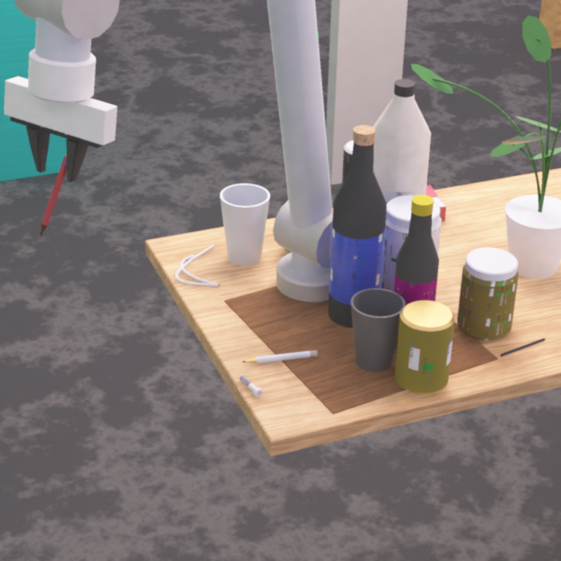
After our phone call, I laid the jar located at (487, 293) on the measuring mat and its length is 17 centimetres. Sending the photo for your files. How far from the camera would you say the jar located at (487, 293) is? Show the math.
Physical span = 17.0 cm (given)
Endpoints: (483, 339), (493, 247)
Apparent span = √((493 - 483)² + (339 - 247)²) = 93 px
Focal length ≈ 1360 px
Distance = focal length · physical span / apparent span = 1360 · 17.0 / 93 = 248.6 cm
